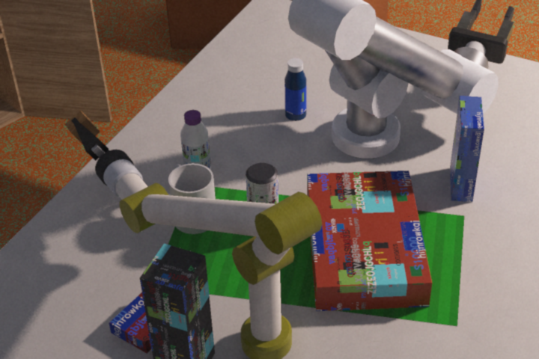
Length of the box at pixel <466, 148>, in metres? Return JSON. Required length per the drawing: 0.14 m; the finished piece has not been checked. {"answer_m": 0.19}
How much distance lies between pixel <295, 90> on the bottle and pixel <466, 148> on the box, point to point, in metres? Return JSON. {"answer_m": 0.38}
